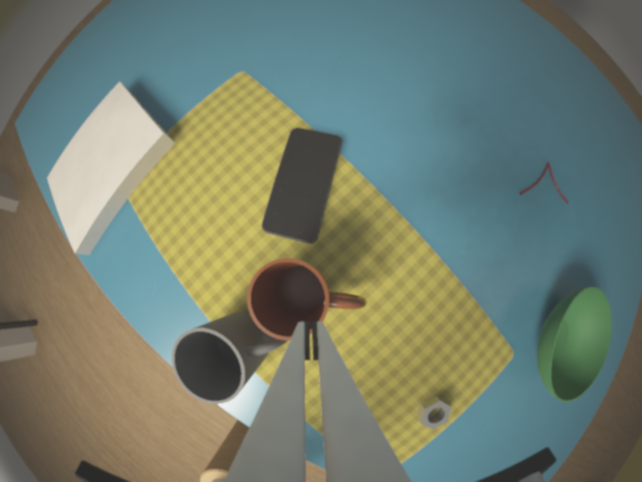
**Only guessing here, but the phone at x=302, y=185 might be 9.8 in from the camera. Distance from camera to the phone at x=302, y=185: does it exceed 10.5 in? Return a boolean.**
True

